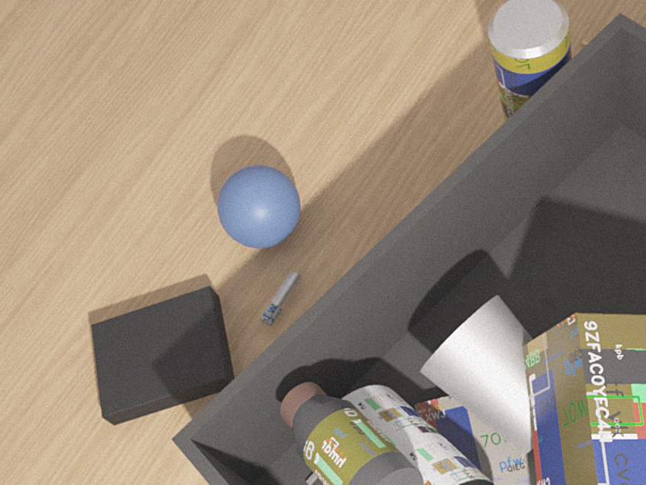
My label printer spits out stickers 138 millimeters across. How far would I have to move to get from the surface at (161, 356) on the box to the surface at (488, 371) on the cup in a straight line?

261 millimeters or so.

